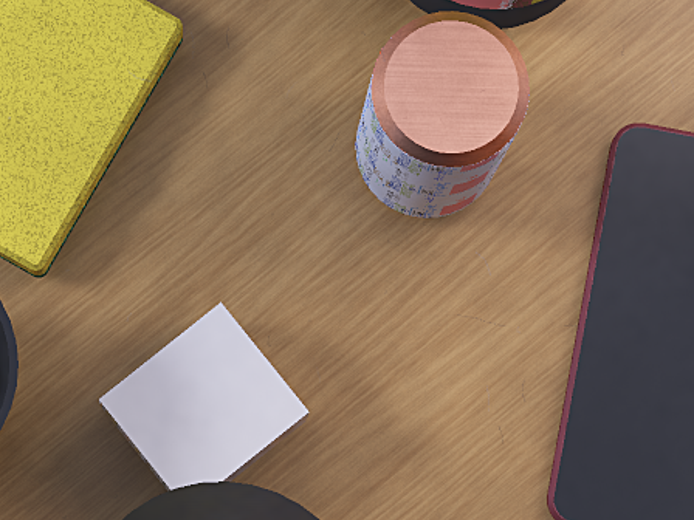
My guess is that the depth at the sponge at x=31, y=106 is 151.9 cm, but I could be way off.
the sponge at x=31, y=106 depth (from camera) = 122.9 cm
